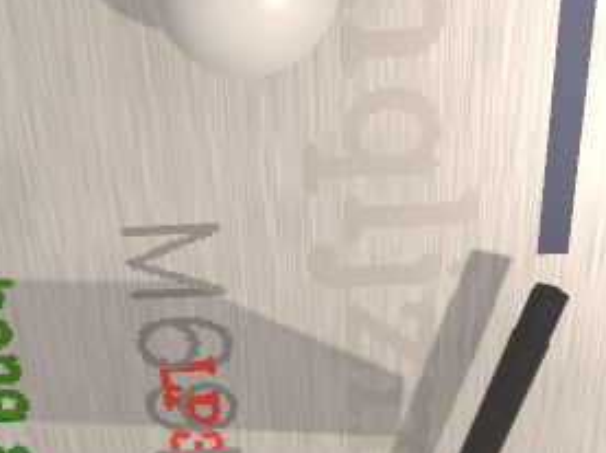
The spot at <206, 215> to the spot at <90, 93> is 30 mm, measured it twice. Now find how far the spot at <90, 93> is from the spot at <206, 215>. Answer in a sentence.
I get 30 mm.

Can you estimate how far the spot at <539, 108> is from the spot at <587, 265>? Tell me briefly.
33 mm

